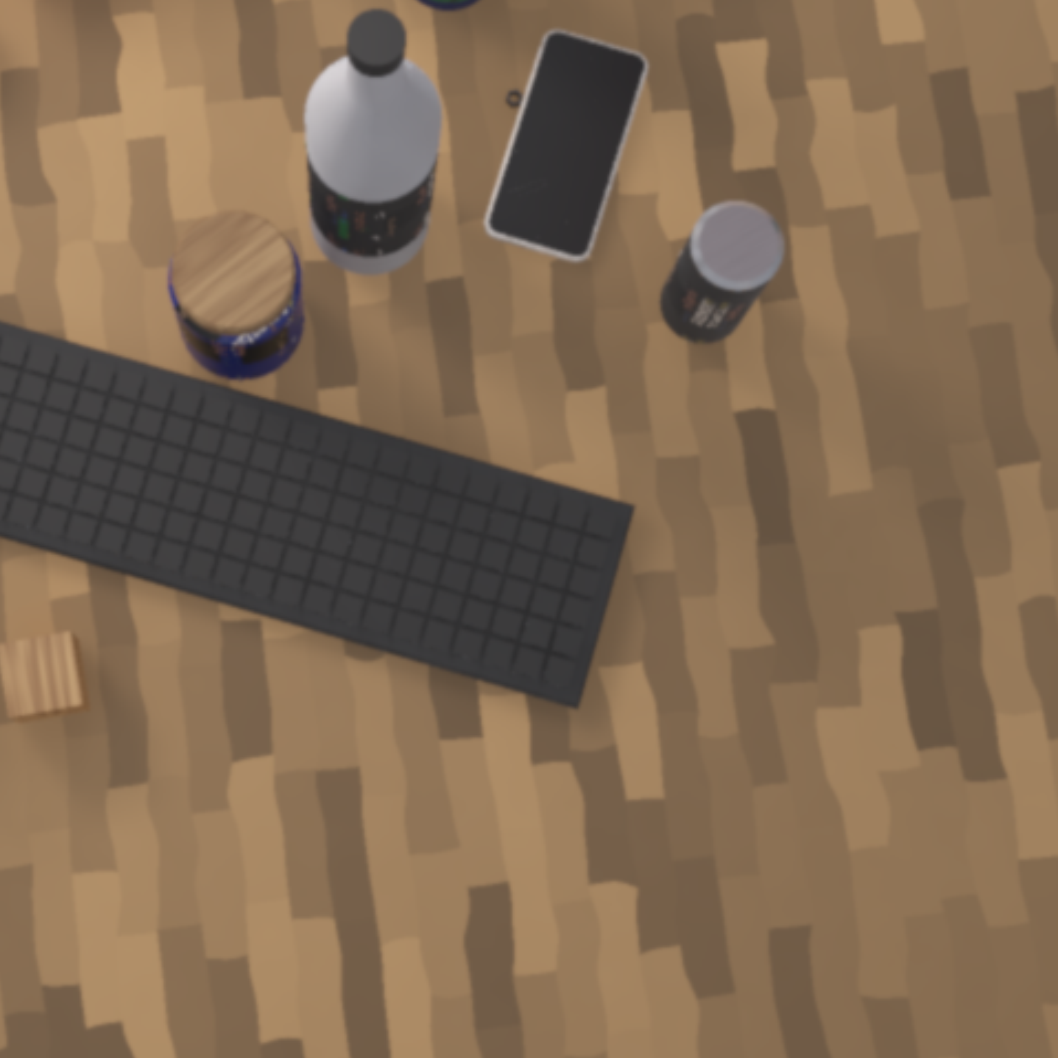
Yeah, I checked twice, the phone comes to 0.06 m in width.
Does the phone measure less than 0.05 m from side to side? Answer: no
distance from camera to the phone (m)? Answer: 1.25 m
